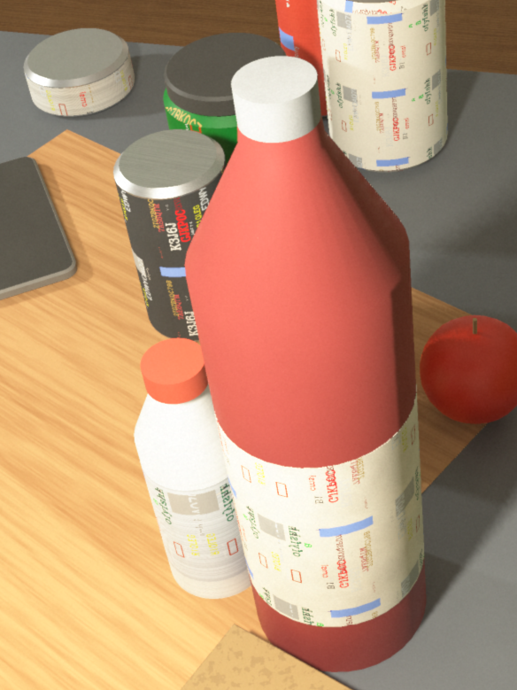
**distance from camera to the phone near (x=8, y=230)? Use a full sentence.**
The distance from the camera to the phone near (x=8, y=230) is 35.4 in.

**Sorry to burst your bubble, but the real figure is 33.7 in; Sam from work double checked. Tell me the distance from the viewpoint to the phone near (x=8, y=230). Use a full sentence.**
The range from the camera to the phone near (x=8, y=230) is 33.7 in.

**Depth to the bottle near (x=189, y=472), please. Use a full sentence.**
The z-distance from the camera to the bottle near (x=189, y=472) is 22.2 in.

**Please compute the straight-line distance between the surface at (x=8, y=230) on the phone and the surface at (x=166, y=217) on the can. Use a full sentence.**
Between the surface at (x=8, y=230) on the phone and the surface at (x=166, y=217) on the can, the distance is 7.9 in.

